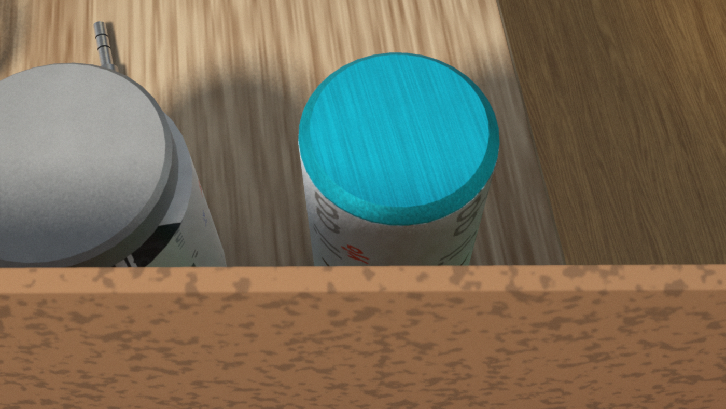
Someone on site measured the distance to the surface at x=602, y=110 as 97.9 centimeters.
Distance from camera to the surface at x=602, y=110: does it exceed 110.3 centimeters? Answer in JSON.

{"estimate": false}

